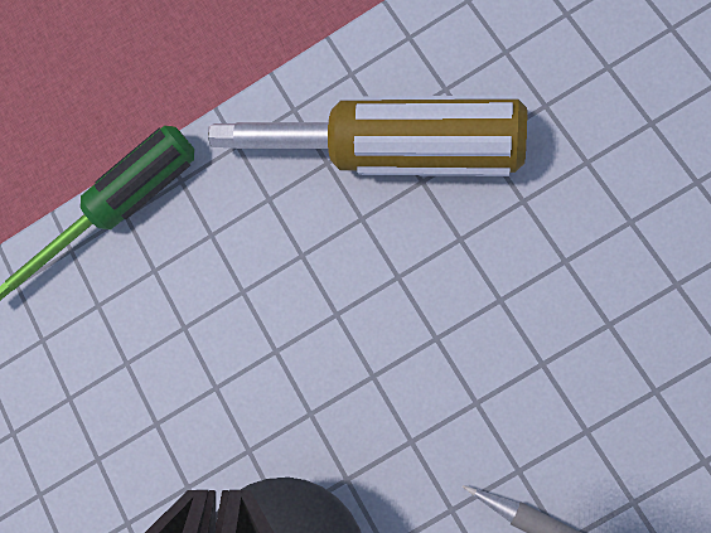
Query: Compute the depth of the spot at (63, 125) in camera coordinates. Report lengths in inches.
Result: 44.8 inches
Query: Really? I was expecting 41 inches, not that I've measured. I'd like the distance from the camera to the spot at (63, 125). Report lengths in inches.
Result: 44.8 inches
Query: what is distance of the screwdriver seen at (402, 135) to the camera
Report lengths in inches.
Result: 11.2 inches
